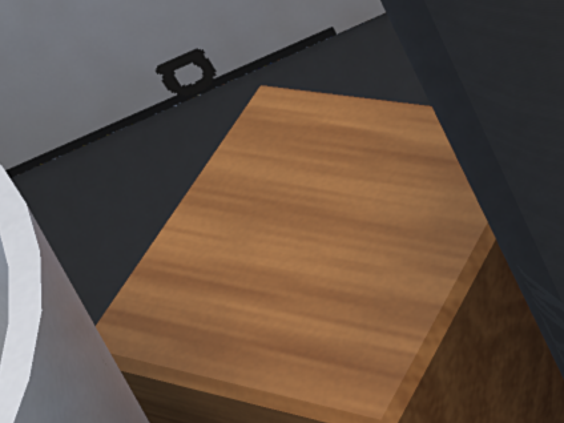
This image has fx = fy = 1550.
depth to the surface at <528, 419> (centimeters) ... 19.7
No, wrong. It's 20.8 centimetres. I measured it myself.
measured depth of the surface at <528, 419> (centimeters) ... 20.8
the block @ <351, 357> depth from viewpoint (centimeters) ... 18.9
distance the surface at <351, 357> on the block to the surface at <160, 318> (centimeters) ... 3
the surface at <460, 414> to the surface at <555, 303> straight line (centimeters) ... 4.9
